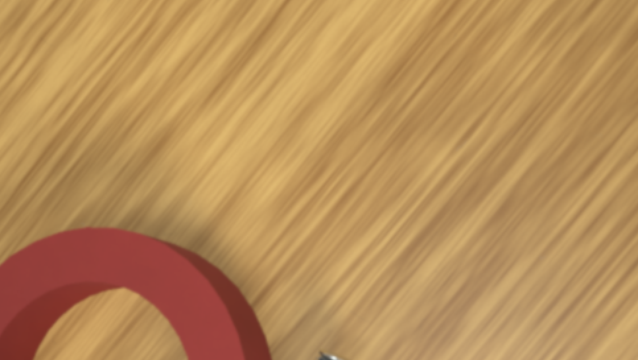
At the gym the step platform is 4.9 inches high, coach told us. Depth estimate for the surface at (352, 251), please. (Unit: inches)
10.4

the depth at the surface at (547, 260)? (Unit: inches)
9.6

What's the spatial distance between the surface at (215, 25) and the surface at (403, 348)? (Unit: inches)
5.2

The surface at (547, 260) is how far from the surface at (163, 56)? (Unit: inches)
6

